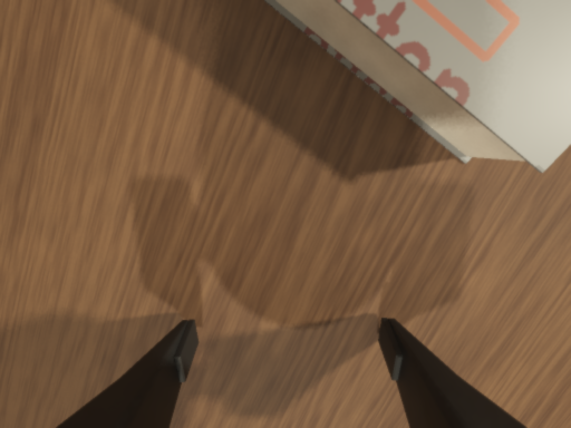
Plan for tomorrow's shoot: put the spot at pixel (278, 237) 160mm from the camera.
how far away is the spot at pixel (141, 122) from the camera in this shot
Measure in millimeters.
110
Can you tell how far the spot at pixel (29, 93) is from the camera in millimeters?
110
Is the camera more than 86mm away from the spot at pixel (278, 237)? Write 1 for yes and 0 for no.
1
